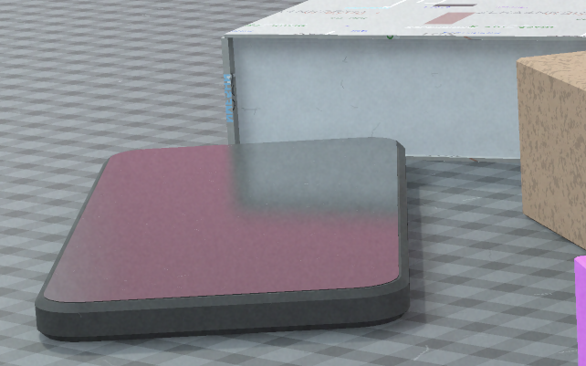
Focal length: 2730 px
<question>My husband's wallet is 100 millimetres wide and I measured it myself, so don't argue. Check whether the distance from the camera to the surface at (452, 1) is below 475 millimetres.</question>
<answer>no</answer>
